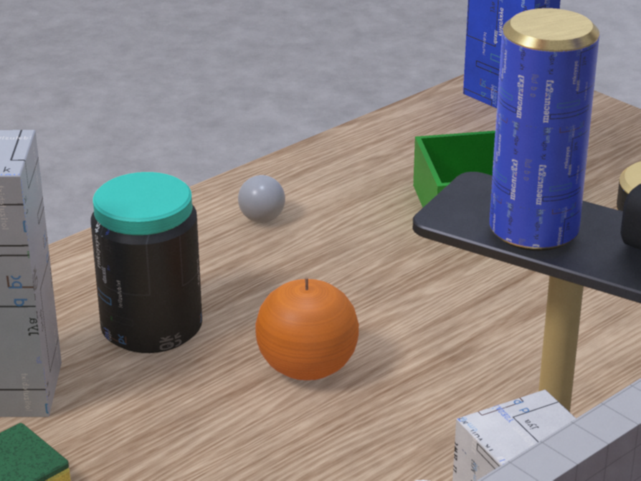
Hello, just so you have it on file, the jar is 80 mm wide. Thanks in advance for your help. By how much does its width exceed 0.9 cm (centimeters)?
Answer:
7.1
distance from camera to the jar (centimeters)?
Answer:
110.8
